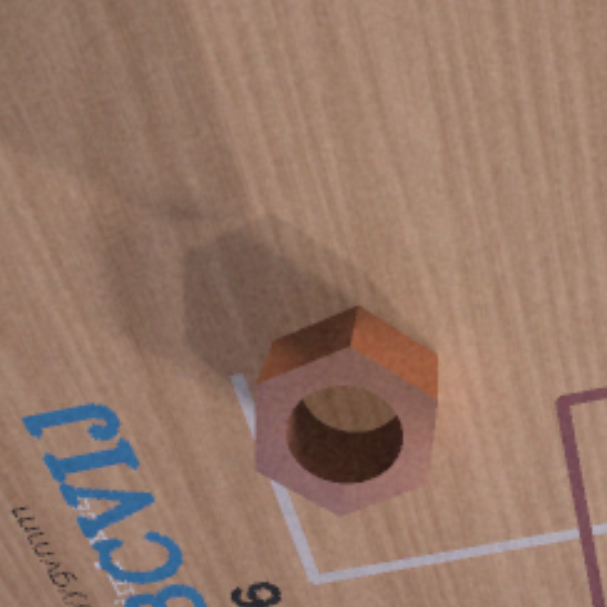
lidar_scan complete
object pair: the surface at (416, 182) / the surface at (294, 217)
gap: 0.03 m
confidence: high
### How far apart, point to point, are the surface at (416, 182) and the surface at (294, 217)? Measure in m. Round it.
0.03

